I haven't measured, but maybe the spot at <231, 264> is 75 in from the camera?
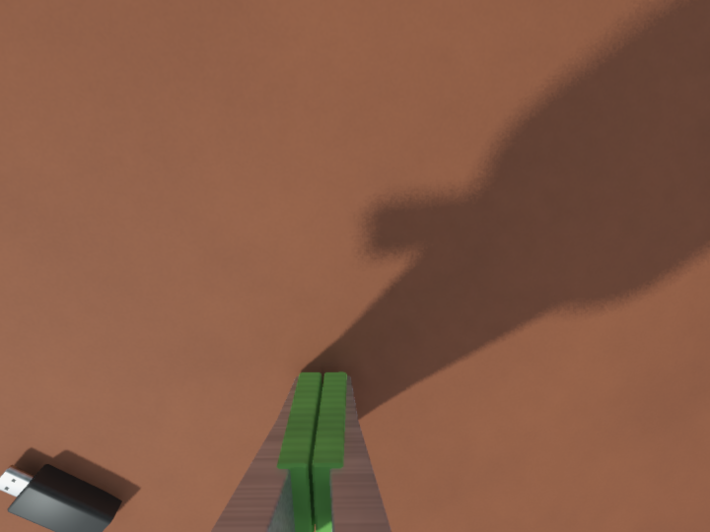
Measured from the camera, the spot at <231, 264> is 4 in away.
